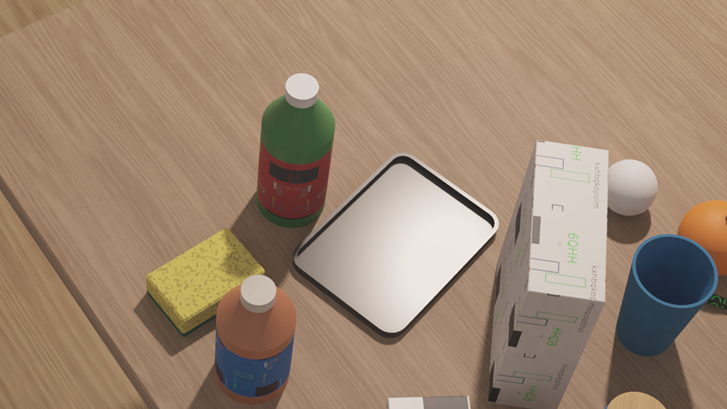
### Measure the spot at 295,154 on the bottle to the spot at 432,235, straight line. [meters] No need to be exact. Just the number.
0.2

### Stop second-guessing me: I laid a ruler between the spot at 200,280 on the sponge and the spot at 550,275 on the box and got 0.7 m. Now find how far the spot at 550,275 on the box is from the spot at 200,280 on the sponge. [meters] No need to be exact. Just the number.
0.7

